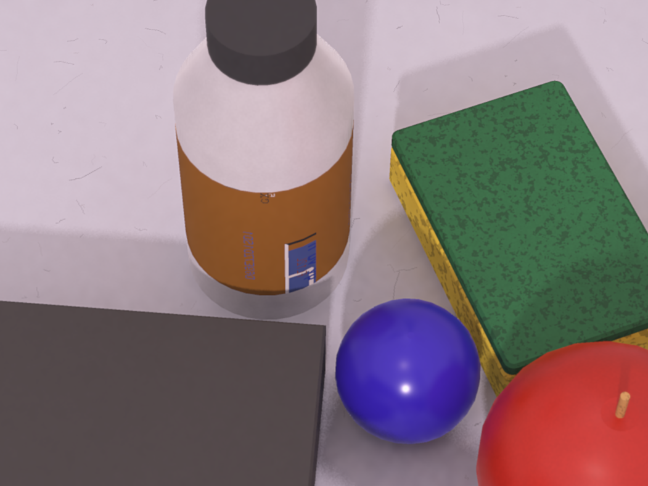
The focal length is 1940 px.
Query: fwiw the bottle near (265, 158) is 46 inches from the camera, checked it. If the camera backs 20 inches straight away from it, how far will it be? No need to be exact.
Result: That comes to 66 inches.
